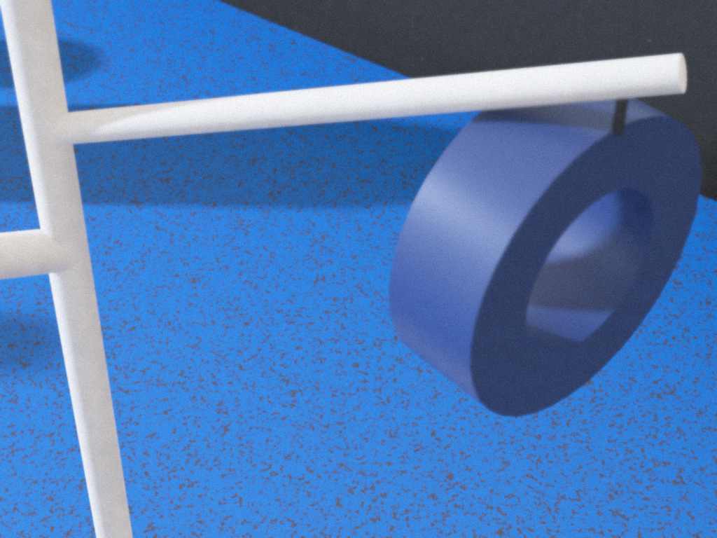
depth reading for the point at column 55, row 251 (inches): 10
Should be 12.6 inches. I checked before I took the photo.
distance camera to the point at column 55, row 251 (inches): 12.6
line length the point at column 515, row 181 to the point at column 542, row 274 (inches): 2.3
